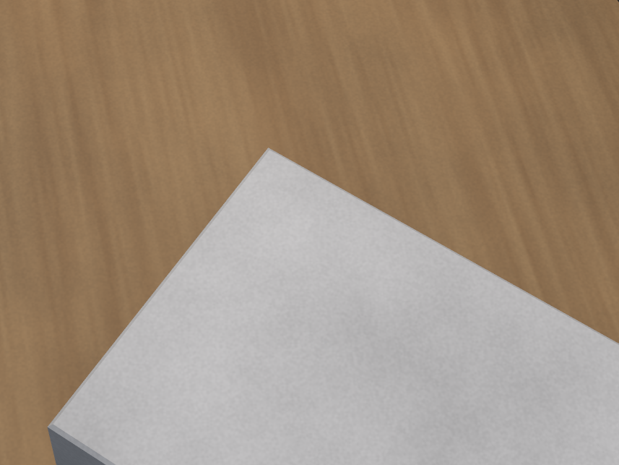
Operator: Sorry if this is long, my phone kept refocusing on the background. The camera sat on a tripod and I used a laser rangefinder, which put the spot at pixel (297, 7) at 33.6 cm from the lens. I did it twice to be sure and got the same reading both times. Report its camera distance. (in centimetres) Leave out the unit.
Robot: 33.6
